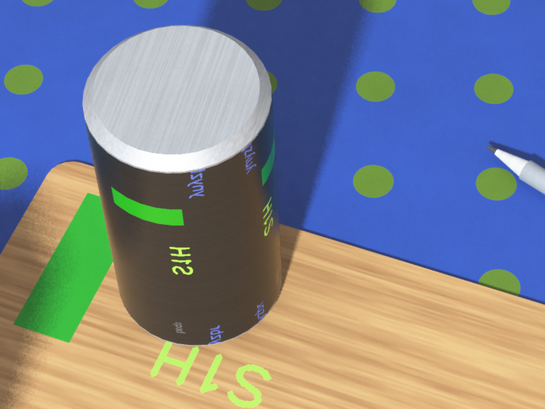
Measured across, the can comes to 6.5 cm.
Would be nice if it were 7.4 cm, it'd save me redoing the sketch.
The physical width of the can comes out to 6.5 cm.
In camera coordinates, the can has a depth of 58.7 cm.
